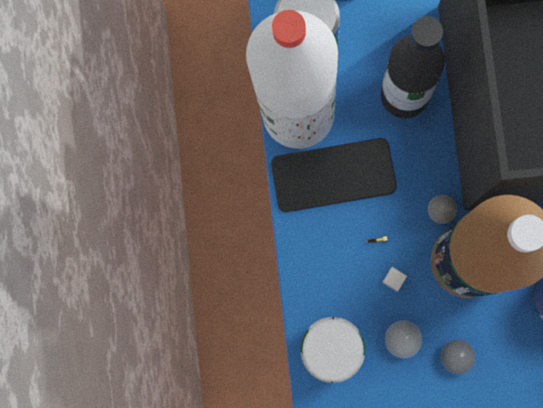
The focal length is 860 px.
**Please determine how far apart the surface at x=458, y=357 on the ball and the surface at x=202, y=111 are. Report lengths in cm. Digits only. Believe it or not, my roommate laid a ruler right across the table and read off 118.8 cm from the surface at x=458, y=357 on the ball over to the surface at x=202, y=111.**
118.8

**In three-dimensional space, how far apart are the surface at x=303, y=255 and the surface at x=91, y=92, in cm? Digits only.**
41.2

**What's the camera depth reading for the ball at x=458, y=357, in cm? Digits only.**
96.3

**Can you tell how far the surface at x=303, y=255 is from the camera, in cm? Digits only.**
102.9

